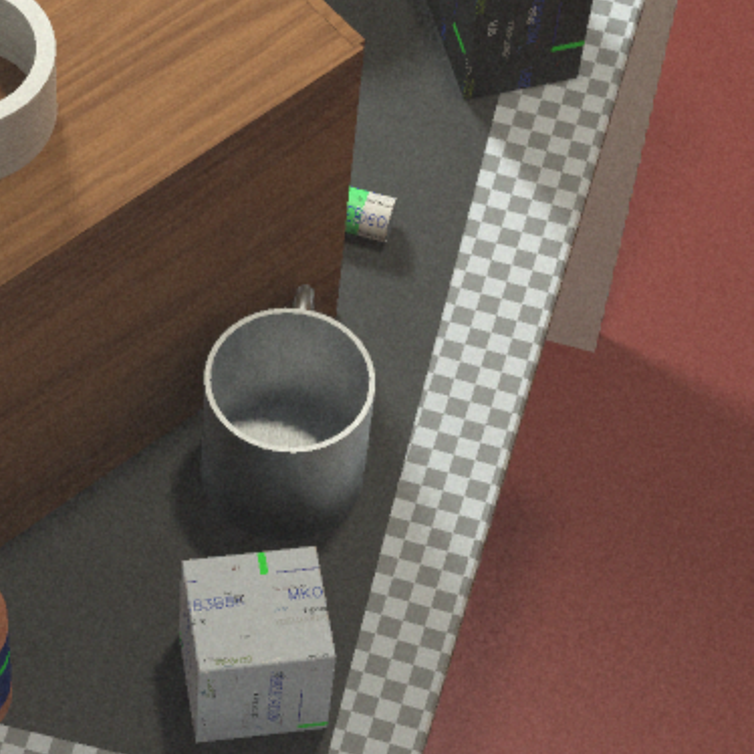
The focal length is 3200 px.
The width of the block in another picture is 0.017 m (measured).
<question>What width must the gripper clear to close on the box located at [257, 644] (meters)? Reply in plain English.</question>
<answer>roughly 0.08 m</answer>
